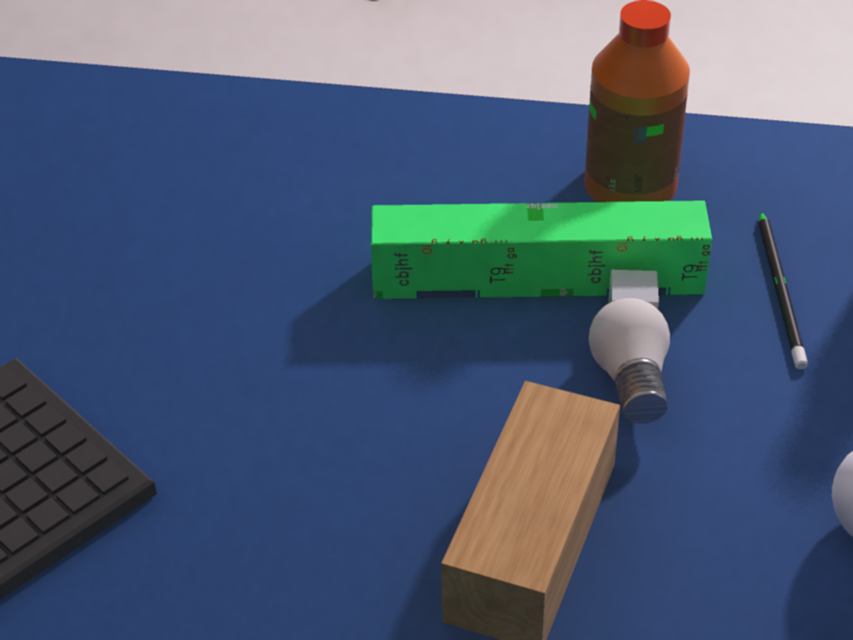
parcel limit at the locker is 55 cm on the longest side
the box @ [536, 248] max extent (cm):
19.7
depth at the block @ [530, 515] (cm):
84.9
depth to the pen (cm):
101.9
